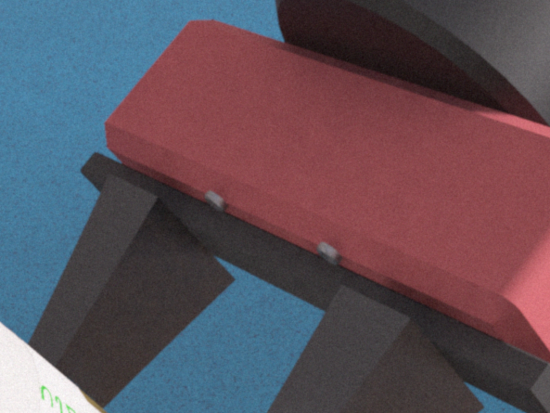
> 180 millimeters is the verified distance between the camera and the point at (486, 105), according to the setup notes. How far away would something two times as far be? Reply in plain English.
Going by the figure you gave, it's 360 millimeters.
